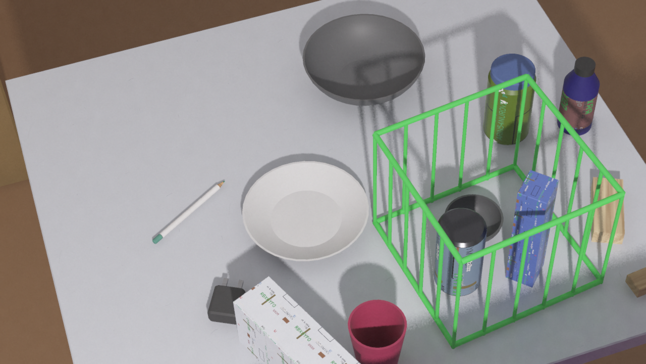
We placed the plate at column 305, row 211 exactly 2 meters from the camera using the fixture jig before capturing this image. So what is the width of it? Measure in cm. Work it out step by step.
Depth ≈ 200.0 cm (as stated)
Endpoints: (242, 211), (368, 211)
Size in pixels = 368 − 242 = 126 px
Focal length ≈ 1240 px
Physical size = depth × size in pixels ÷ focal length = 200.0 × 126 ÷ 1240 = 20.3 cm
